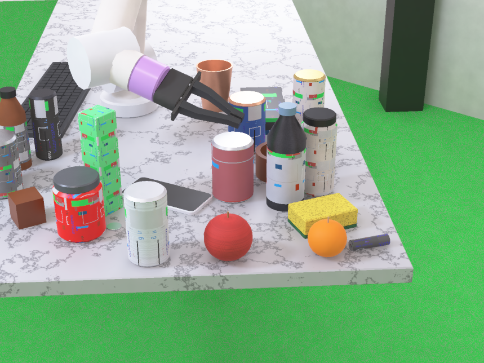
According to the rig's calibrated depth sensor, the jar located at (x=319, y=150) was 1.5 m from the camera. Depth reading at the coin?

1.5 m

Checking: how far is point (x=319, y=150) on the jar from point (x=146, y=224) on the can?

0.4 m

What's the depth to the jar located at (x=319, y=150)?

1.5 m

